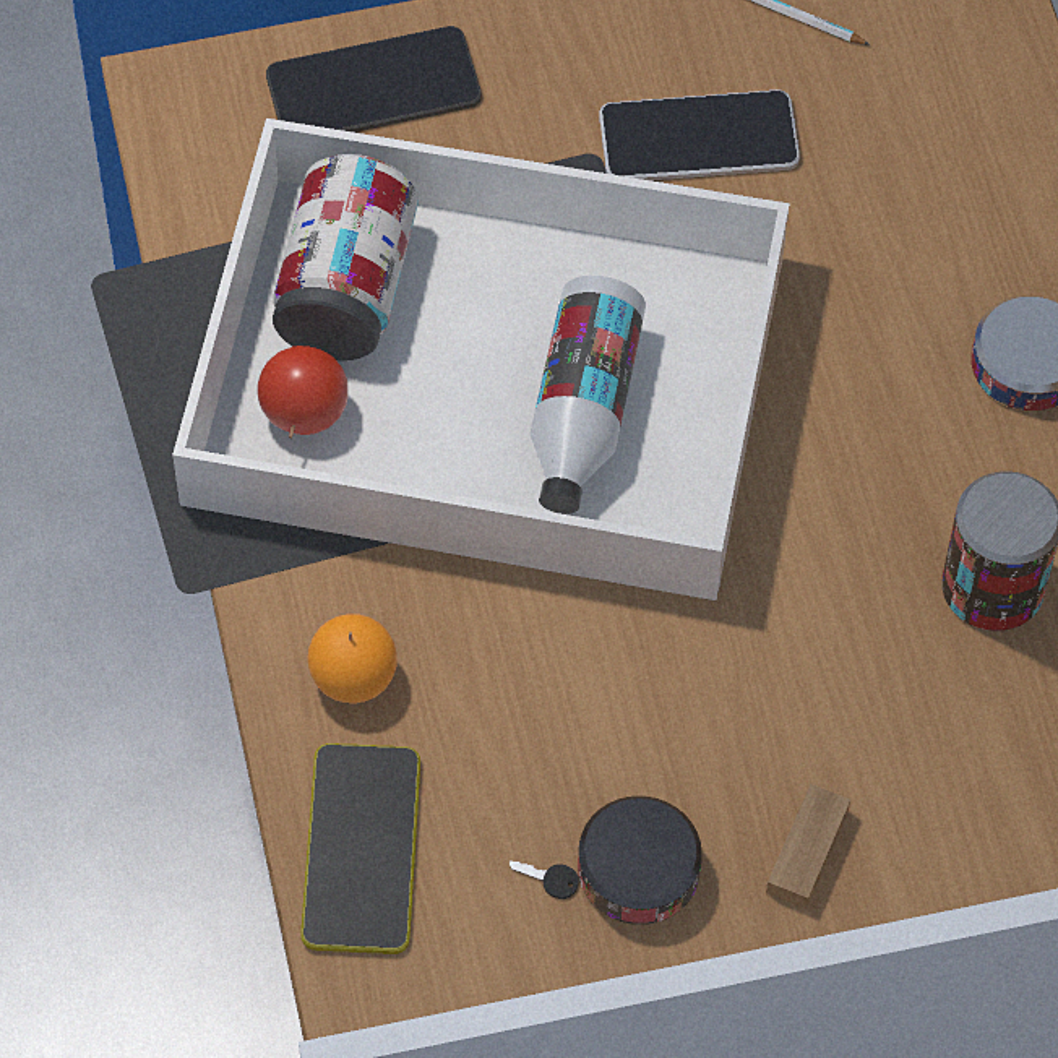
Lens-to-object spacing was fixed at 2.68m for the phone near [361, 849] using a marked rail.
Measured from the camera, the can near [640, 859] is 2.64m away.
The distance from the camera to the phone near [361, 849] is 2.68m.
